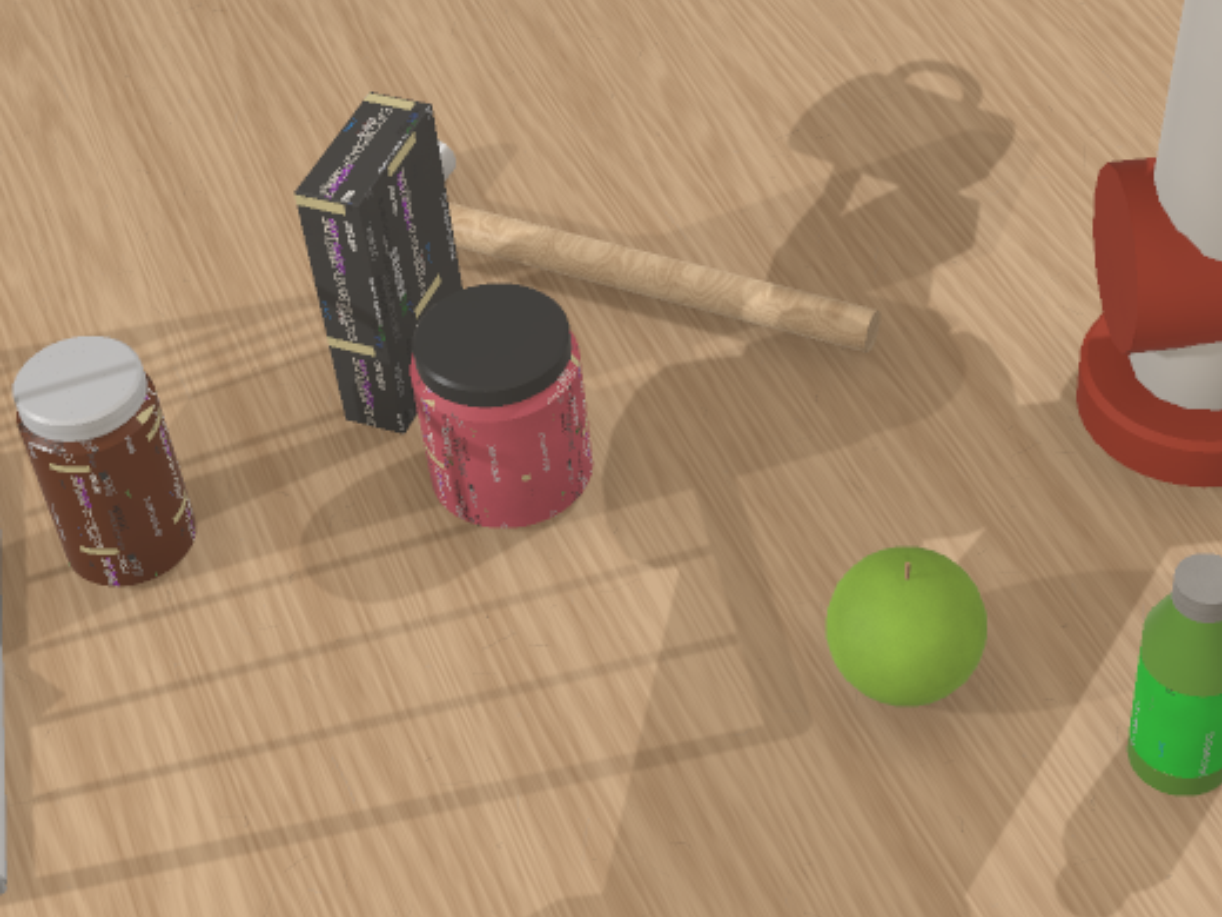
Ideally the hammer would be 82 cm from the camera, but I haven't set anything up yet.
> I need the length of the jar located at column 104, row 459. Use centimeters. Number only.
13.5
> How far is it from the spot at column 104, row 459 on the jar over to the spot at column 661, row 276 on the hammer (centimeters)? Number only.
34.8
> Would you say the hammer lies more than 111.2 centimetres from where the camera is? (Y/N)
Y
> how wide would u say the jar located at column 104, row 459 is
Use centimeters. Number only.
6.8
